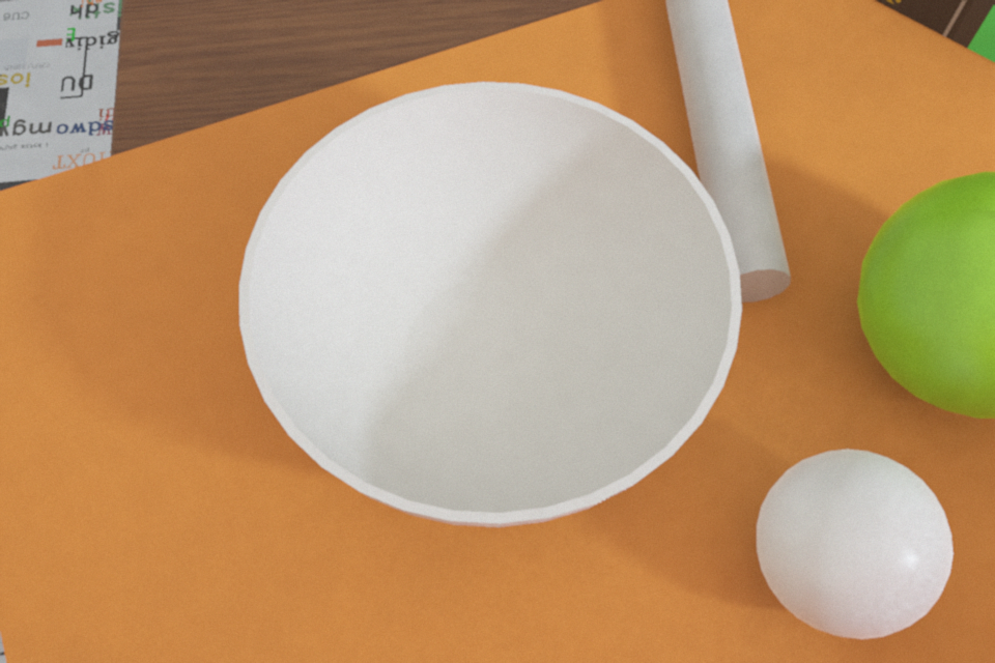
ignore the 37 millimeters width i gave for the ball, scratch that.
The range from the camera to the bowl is 374 millimeters.
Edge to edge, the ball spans 55 millimeters.
